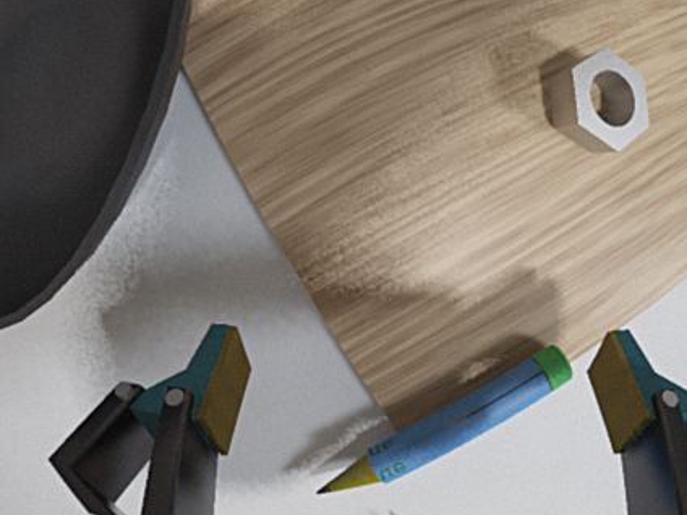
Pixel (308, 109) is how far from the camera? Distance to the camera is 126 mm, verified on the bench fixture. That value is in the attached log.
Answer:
126 mm
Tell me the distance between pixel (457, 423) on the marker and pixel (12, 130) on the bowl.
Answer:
200 mm
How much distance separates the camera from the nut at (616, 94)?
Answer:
118 mm
